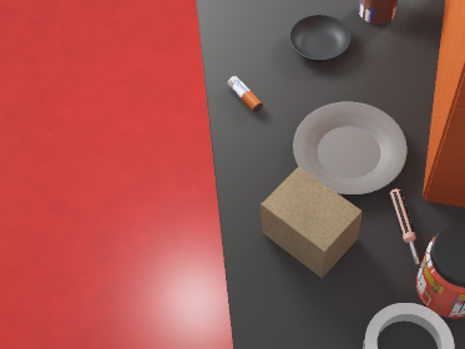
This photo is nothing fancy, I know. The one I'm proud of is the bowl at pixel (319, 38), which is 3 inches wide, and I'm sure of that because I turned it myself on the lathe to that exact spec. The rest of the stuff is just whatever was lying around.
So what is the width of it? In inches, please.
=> 3 inches, as you mentioned.
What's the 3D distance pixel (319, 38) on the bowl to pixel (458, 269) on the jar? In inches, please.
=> It comes to 15.2 inches.
